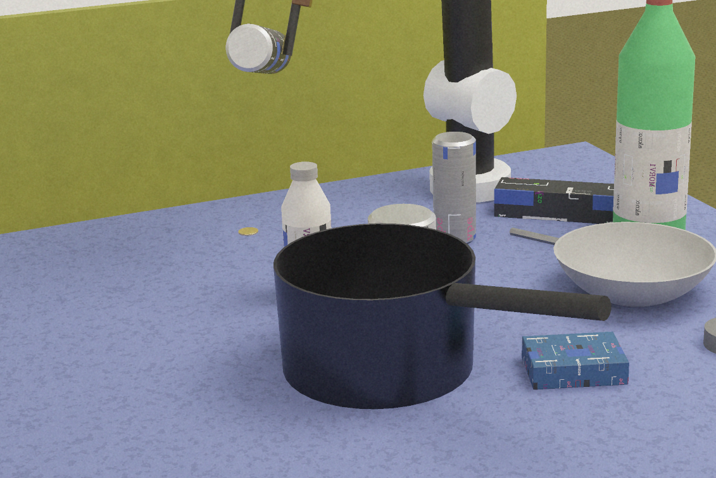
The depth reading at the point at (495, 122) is 1.8 m.
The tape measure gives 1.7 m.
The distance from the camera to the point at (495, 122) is 1.7 m.
